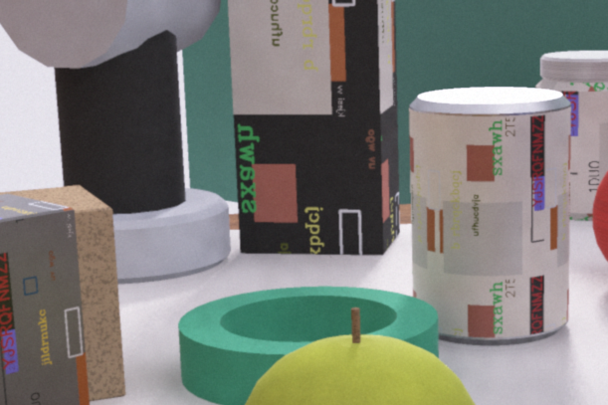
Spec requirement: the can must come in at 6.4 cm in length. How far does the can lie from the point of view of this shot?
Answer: Depth: 62.3 cm.
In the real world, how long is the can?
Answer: 12 cm or so.
